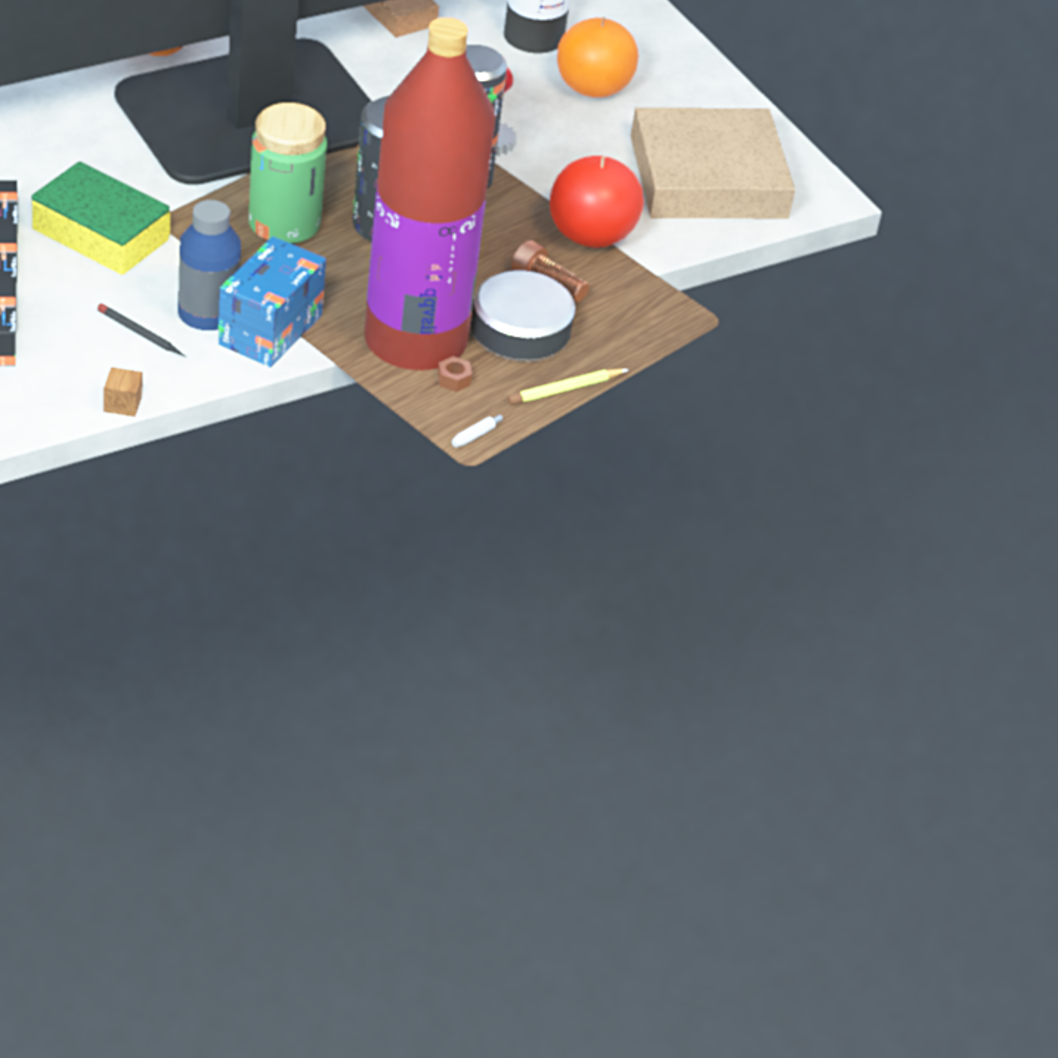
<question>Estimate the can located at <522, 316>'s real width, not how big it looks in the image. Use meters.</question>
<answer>About 0.08 m</answer>
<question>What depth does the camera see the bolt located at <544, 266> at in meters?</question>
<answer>About 2.35 m</answer>
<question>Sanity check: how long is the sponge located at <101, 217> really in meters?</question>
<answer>About 0.12 m</answer>
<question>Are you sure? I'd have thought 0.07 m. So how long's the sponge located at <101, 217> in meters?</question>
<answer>About 0.12 m</answer>
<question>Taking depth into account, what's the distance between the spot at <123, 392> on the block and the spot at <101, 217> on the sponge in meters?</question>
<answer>About 0.21 m</answer>
